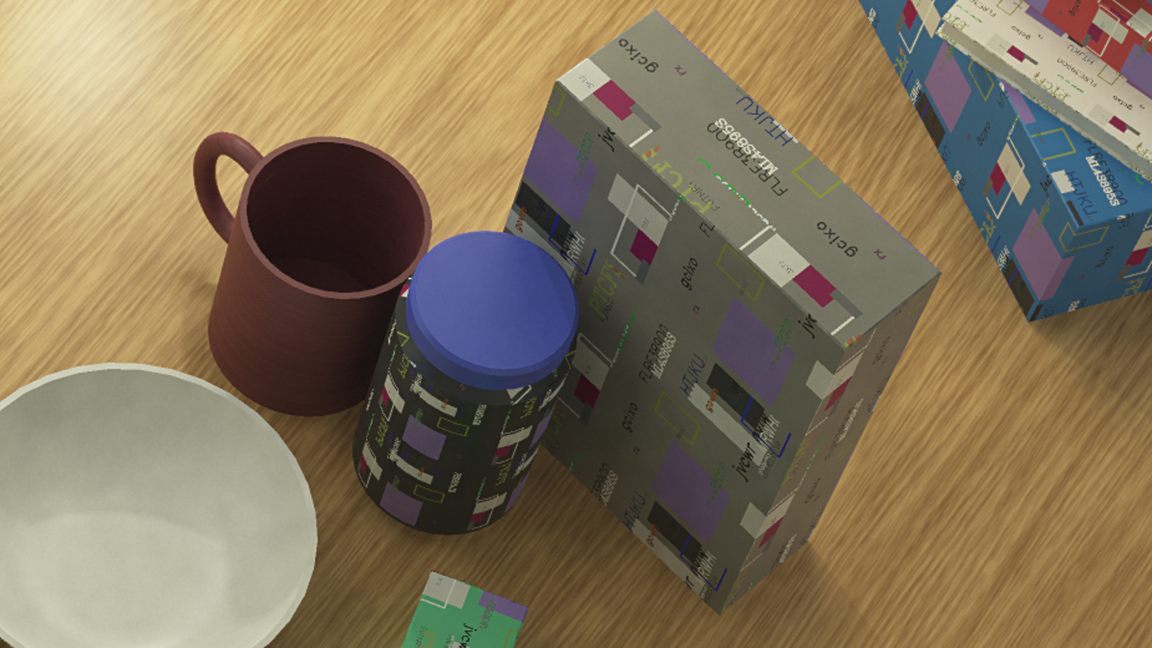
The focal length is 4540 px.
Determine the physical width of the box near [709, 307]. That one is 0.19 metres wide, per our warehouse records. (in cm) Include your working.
Real size = 19.0 cm (given)
No estimate is needed, so the answer is 19.0 cm.
